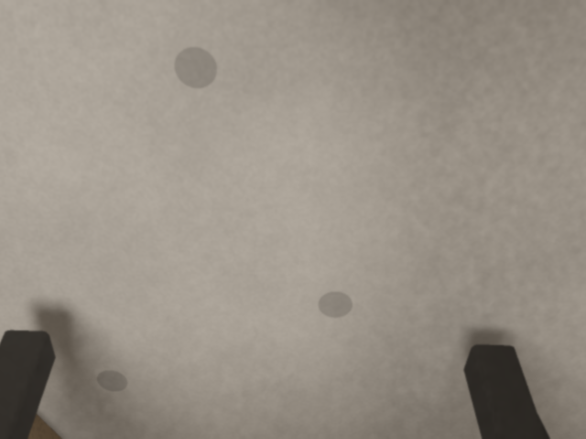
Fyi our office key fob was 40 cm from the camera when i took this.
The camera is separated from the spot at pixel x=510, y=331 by 14 cm.
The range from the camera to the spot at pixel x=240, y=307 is 13.9 cm.
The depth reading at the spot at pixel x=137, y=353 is 14.8 cm.
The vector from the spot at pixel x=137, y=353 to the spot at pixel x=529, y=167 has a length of 9.4 cm.
